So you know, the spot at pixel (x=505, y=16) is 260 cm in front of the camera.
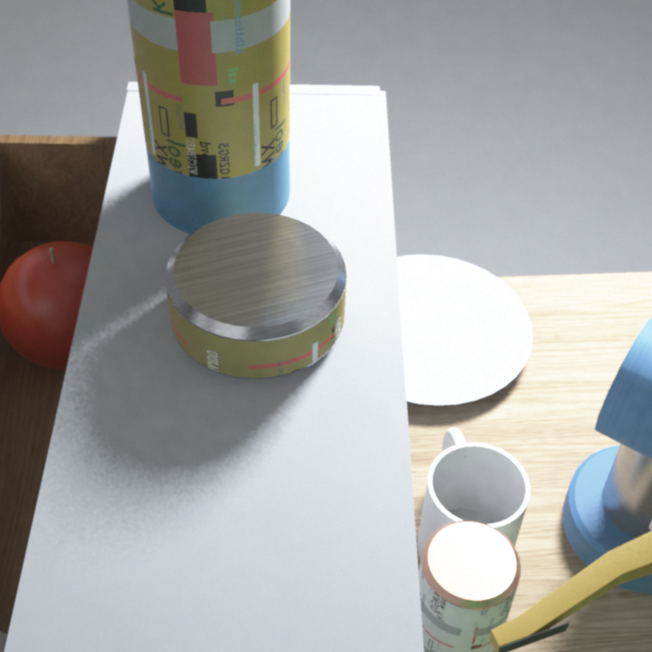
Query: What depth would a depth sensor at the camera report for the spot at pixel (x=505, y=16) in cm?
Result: 260 cm
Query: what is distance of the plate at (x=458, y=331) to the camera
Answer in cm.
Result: 100.2 cm
